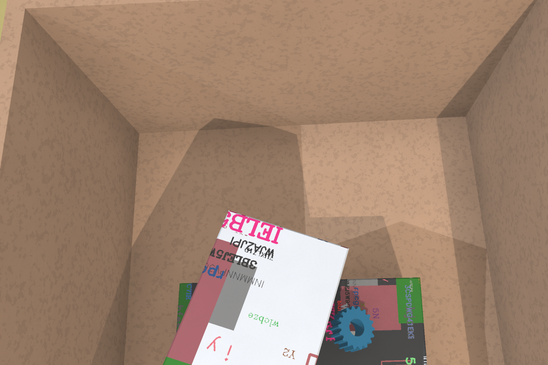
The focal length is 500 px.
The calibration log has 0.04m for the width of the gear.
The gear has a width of 0.04m.
